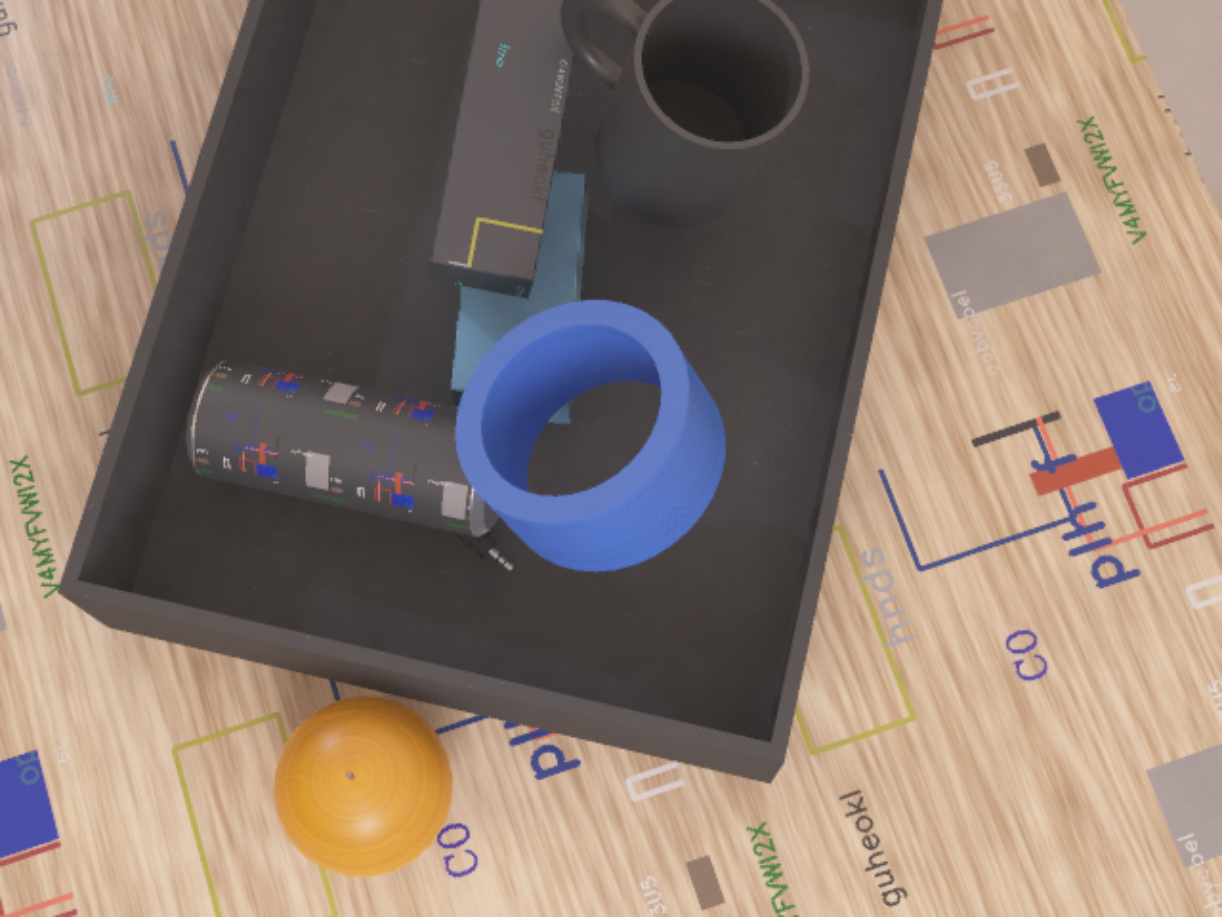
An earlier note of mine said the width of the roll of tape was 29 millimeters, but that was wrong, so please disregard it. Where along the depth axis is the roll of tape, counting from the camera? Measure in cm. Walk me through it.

Actual size ≈ 10.9 cm
Edges: (502, 337), (685, 532)
Size in the image = √((685 - 502)² + (532 - 337)²) = 267 px
Focal length ≈ 1840 px
Distance = focal length × actual size / size in the image = 1840 × 10.9 / 267 = 75.1 cm
